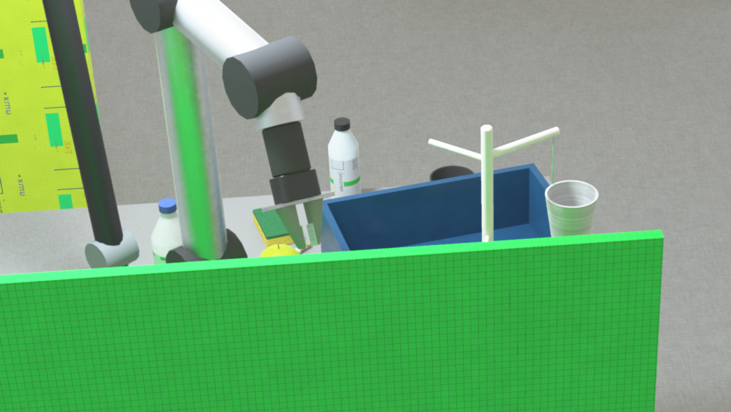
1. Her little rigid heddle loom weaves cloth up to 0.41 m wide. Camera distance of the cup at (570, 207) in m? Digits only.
2.62
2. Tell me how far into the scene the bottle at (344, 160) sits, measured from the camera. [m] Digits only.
3.19
